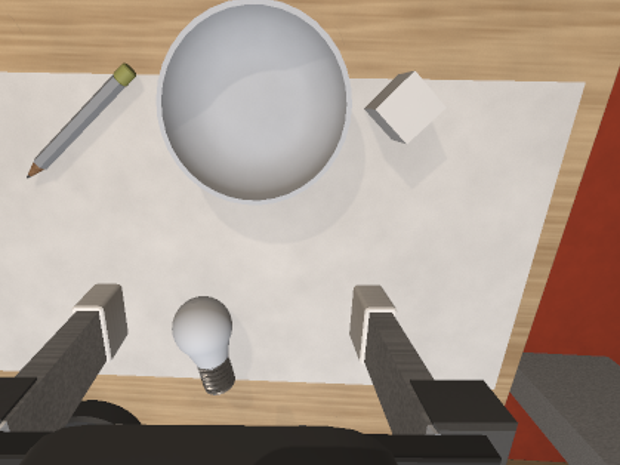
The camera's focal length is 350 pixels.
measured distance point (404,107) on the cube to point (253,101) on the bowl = 0.092 metres.
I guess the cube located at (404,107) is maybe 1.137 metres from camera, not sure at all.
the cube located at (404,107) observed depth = 0.211 metres.
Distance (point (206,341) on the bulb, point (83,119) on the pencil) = 0.168 metres.
